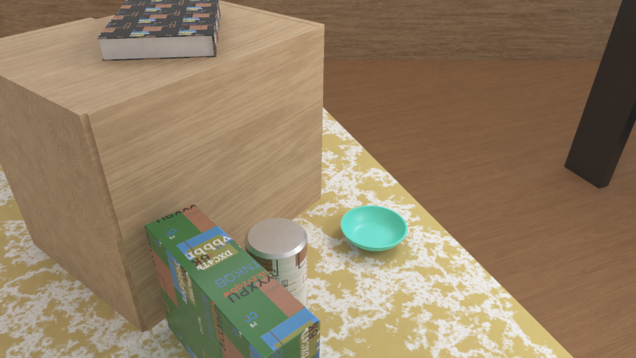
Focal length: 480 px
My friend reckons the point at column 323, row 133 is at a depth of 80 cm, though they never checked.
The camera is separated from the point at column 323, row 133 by 101.1 cm.
